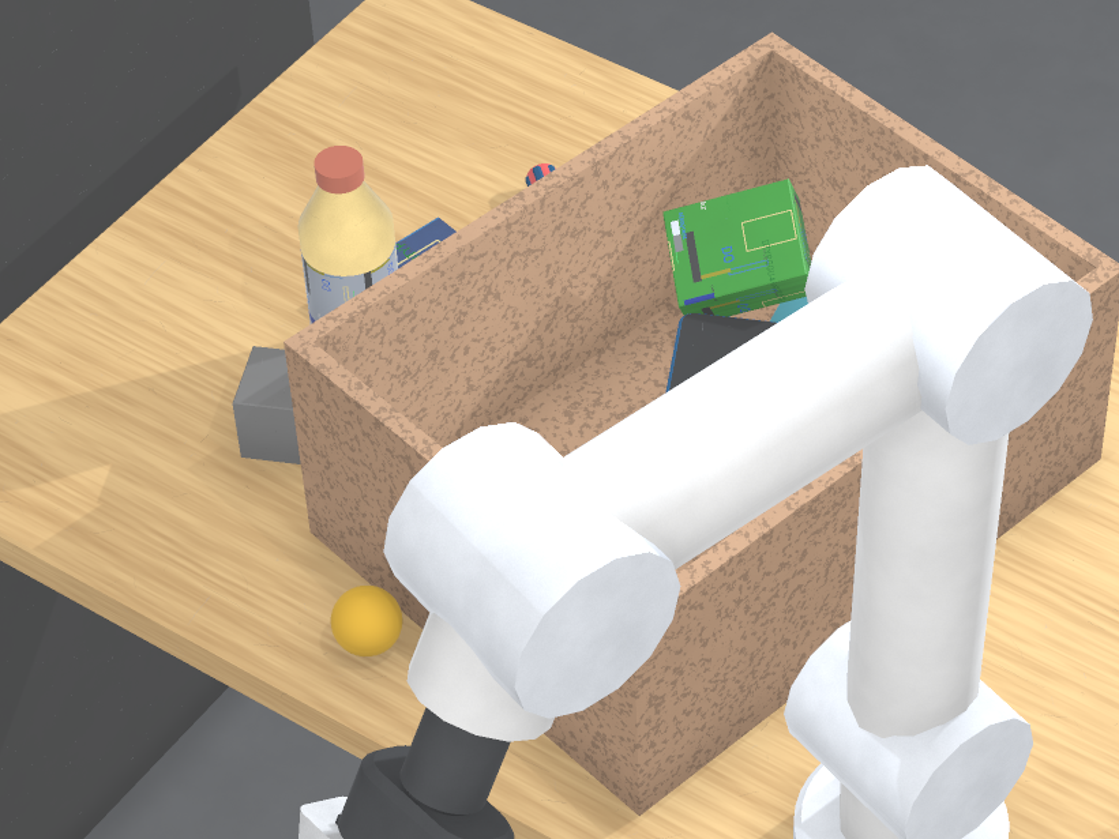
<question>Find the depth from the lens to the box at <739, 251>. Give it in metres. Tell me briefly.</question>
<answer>Around 2 m.</answer>
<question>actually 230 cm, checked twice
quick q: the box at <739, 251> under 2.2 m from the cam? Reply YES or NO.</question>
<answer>NO</answer>
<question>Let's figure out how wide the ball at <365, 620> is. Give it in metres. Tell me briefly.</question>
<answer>0.05 m</answer>
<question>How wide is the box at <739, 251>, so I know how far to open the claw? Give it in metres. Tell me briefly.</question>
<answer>0.1 m wide.</answer>
